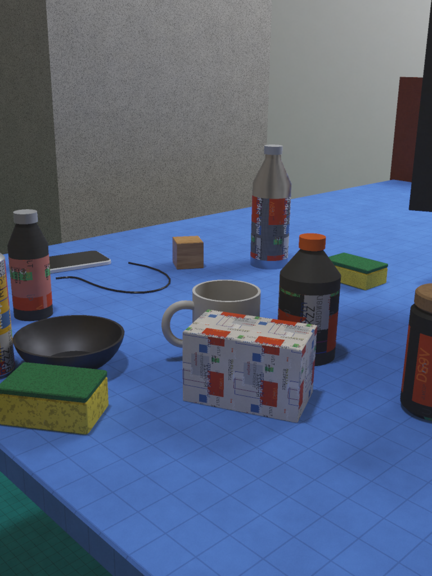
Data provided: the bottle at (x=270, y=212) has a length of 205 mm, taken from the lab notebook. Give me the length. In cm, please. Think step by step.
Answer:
Physical size = 20.5 cm (as stated)
There's nothing to calculate: the length is 20.5 cm.
